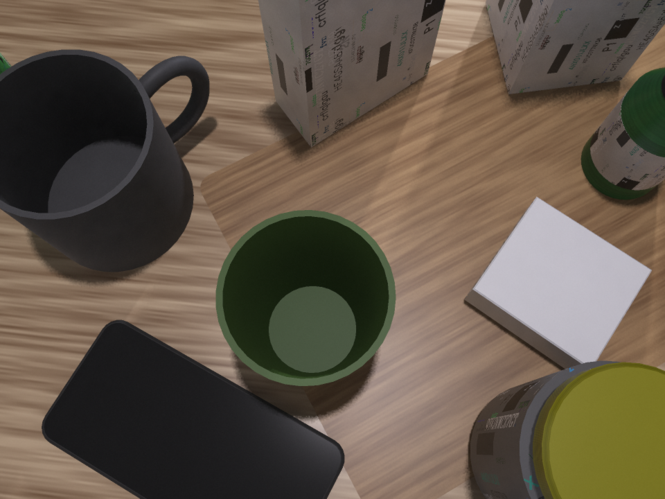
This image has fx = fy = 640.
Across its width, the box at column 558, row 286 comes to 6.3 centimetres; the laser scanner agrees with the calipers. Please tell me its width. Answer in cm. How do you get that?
Physical size = 6.3 cm, as given
There's nothing to calculate: the width is 6.3 cm.
